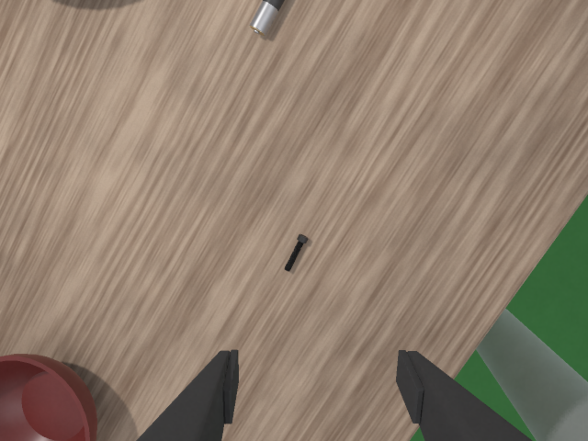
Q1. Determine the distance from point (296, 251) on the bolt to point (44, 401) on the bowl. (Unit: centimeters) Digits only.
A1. 20.2

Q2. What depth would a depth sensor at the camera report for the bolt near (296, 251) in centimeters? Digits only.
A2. 25.3

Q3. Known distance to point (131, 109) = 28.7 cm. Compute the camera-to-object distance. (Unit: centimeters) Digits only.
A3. 28.7

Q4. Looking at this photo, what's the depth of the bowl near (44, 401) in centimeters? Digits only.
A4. 31.3

